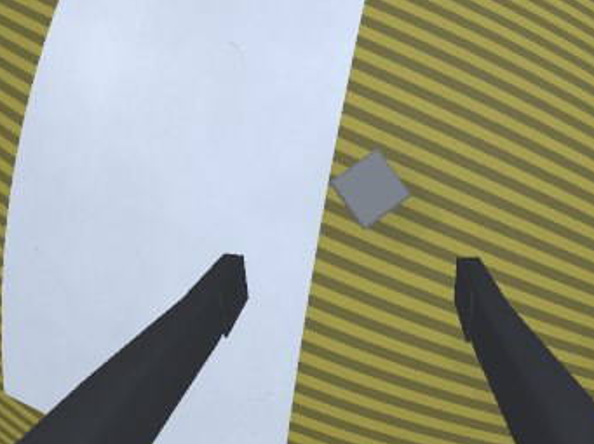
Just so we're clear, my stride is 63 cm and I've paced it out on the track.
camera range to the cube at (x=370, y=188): 23 cm
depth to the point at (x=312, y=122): 26 cm
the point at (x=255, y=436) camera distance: 28 cm
